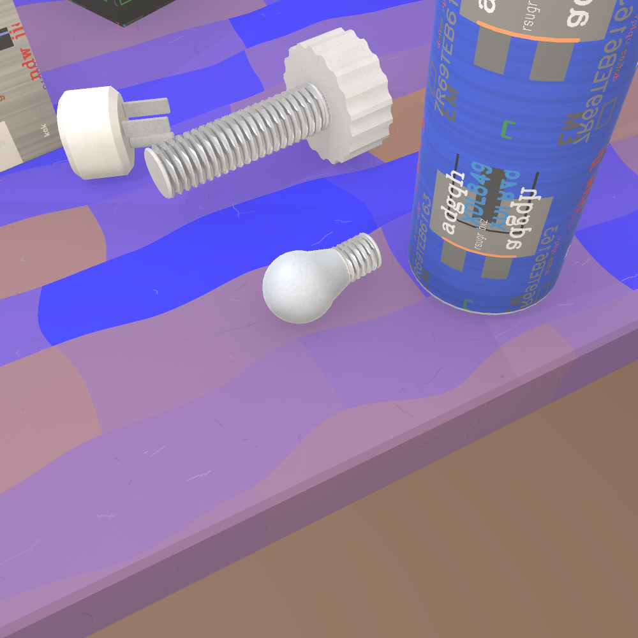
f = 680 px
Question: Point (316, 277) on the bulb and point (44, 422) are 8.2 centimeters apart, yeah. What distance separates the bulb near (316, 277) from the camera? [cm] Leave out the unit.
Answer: 18.6

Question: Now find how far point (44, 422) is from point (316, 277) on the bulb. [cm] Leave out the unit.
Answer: 8.2

